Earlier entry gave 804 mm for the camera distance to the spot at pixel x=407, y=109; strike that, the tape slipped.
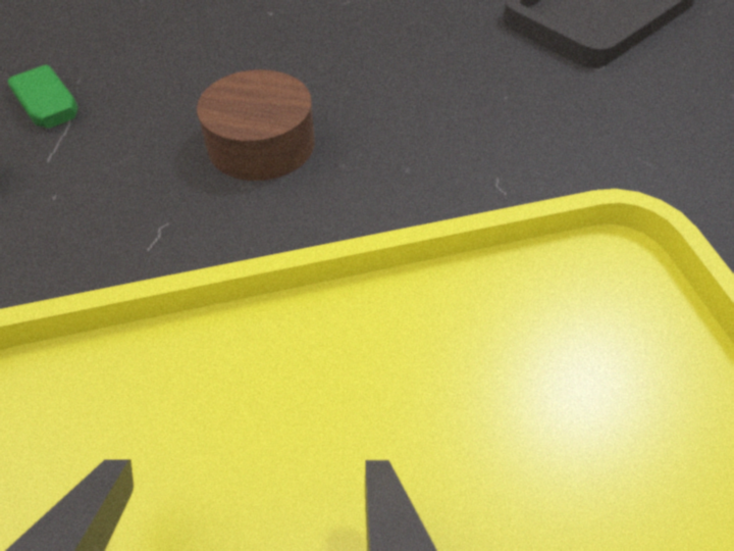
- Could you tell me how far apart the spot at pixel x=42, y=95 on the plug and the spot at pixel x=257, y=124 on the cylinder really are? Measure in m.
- 0.109 meters.
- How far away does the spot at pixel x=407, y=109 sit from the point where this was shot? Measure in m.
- 0.291 meters.
